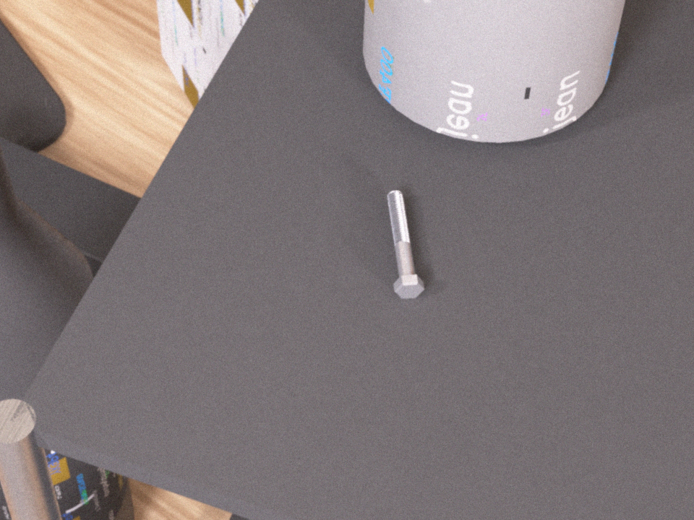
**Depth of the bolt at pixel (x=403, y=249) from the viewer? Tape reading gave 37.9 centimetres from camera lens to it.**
37.9 centimetres

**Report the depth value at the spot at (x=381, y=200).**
about 39.5 centimetres

